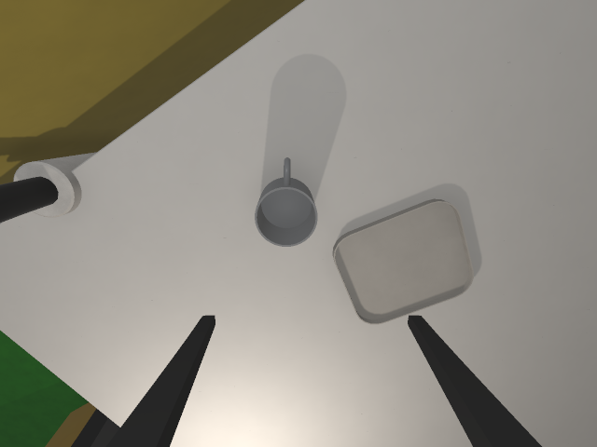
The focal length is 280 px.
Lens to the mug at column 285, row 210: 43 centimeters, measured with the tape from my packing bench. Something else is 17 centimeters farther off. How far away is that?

60 centimeters

